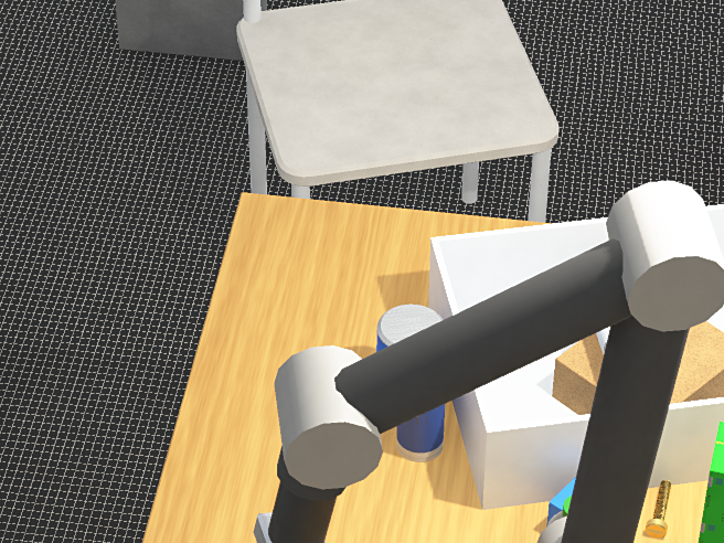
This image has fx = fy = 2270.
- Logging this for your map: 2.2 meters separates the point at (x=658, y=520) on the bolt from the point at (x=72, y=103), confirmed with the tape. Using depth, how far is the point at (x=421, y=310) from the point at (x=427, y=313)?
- about 0.01 meters
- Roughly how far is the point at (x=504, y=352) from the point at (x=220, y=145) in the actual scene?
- about 2.37 meters
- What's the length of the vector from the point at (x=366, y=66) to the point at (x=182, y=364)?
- about 0.6 meters
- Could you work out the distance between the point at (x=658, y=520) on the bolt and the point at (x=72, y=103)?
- 2.2 meters
